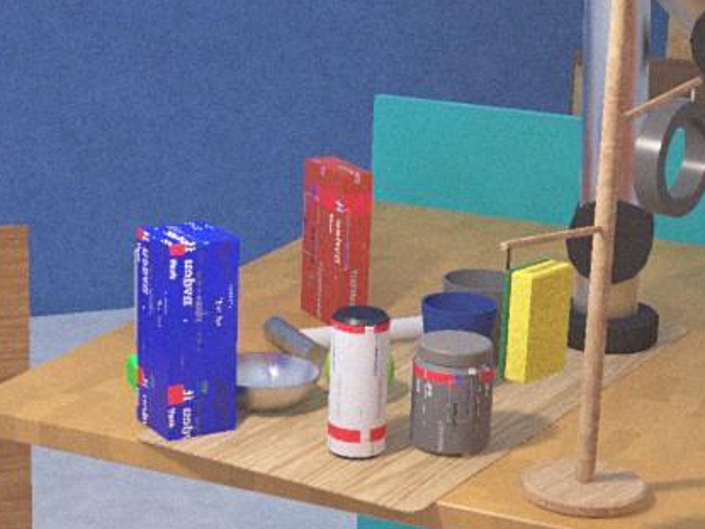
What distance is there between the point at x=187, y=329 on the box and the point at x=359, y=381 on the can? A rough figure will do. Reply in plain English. About 17cm.
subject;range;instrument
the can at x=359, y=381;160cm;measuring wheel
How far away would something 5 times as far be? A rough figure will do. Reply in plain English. That comes to 800cm.
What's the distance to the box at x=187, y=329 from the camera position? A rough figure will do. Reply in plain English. That's 163cm.
